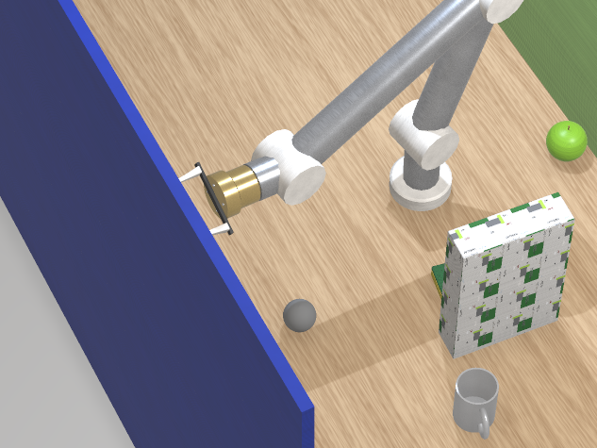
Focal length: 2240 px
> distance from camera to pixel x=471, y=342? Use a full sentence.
Pixel x=471, y=342 is at a depth of 3.76 m.
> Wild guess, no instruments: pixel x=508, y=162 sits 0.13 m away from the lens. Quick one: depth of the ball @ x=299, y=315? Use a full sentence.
The camera is separated from the ball @ x=299, y=315 by 3.77 m.
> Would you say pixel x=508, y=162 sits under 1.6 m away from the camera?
no
